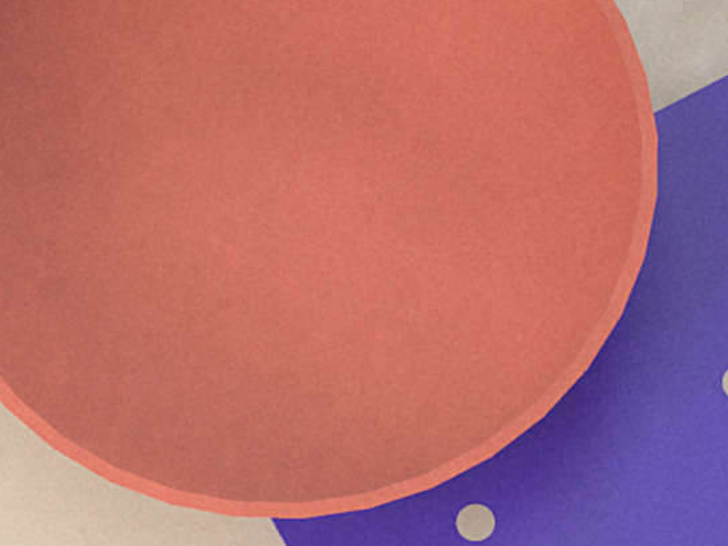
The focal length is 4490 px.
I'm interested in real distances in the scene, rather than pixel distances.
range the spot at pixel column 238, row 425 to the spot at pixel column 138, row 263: 41 millimeters
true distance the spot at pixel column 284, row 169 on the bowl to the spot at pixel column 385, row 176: 20 millimeters
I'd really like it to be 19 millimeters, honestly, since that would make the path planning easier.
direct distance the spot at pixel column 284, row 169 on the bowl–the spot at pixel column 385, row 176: 20 millimeters
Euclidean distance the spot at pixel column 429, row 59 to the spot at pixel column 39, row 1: 79 millimeters
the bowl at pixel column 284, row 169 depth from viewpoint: 901 millimeters
